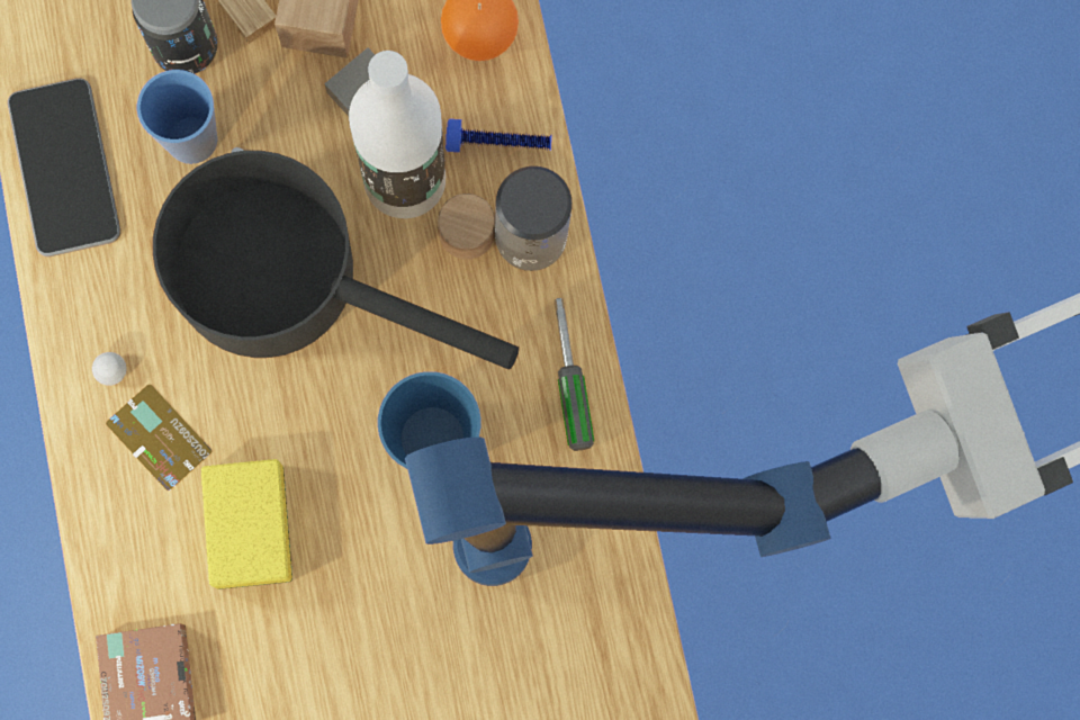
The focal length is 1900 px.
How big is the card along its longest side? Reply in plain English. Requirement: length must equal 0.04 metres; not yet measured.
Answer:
The span of the card along its longest direction is 0.09 metres.
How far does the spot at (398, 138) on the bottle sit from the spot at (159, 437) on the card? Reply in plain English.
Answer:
Straight-line distance, the spot at (159, 437) on the card to the spot at (398, 138) on the bottle: 0.37 metres.
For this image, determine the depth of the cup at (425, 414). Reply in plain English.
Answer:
Along the camera's viewing axis, the cup at (425, 414) is 1.72 metres out.
